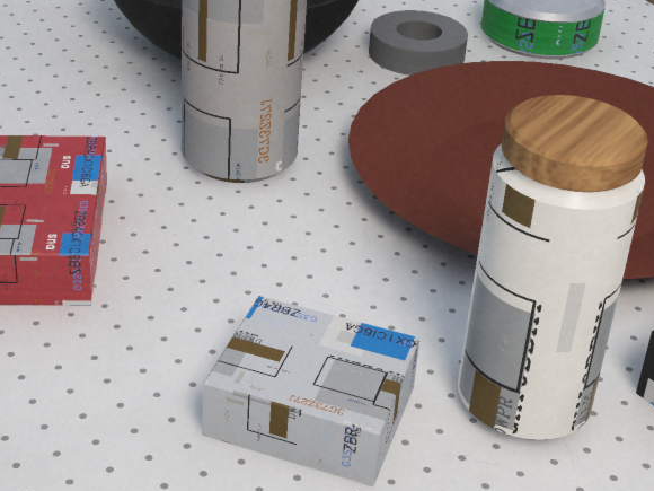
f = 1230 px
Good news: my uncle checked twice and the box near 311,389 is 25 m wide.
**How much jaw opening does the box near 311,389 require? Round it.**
About 0.08 m, going by the photo. Is 25 m a typo?

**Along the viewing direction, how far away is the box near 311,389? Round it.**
0.52 m

